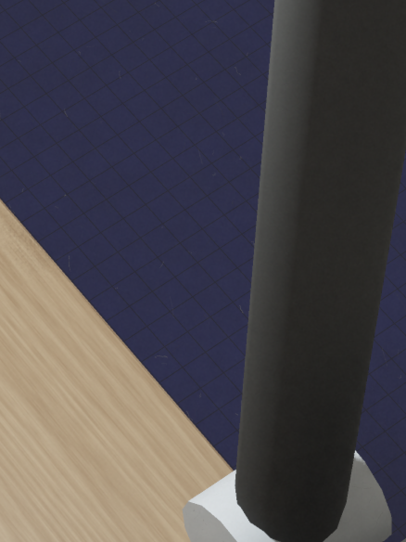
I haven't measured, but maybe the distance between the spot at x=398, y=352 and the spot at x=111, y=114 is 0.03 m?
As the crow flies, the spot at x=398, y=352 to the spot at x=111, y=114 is 0.452 m.
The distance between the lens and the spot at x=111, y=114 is 2.75 m.
